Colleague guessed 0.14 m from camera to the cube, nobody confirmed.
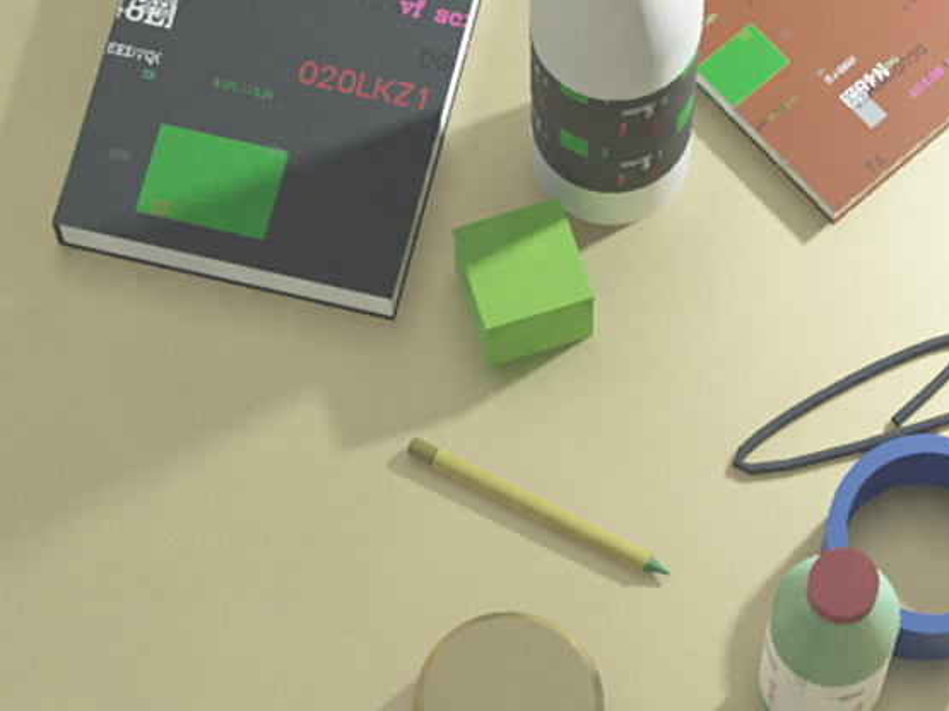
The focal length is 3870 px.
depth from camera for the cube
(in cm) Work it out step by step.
Actual size ≈ 5.6 cm
Edges: (466, 300), (579, 262)
Apparent size = √((579 − 466)² + (300 − 262)²) = 119 px
Distance from the camera = focal length × actual size / apparent size = 3870 × 5.6 / 119 = 182.1 cm
